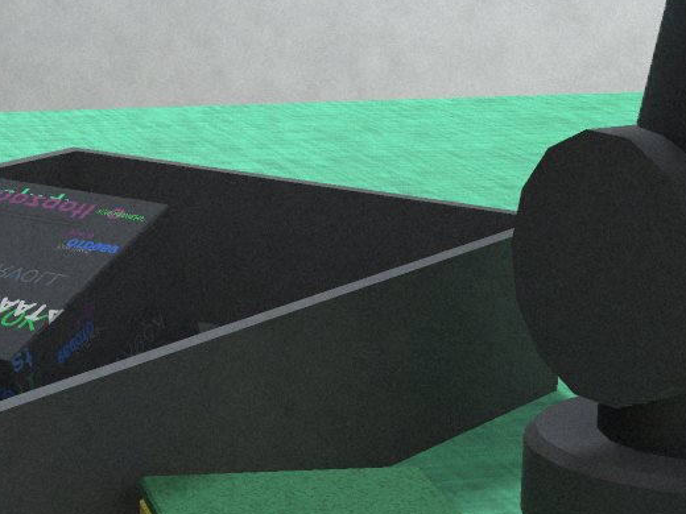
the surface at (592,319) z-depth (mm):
883
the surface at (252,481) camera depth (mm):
829
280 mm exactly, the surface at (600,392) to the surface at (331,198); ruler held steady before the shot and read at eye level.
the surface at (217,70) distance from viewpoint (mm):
4580
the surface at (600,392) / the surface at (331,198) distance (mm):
280
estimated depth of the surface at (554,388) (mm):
1100
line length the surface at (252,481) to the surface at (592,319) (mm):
136
